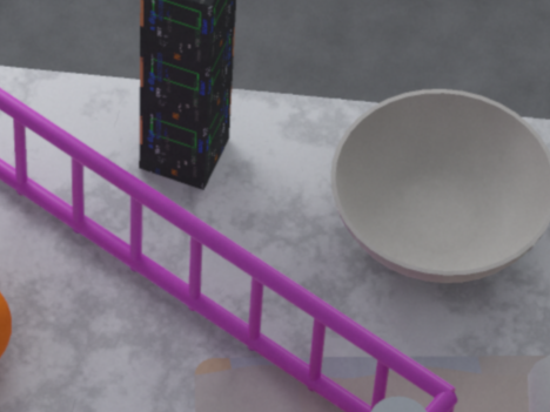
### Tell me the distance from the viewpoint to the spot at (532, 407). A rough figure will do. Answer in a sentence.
Relative to the camera, the spot at (532, 407) sits at a depth of 1.7 metres.

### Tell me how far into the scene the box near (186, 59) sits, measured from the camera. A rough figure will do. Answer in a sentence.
The distance between the lens and the box near (186, 59) is 1.9 metres.

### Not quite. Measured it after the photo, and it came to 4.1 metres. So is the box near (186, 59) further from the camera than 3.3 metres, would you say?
Yep.

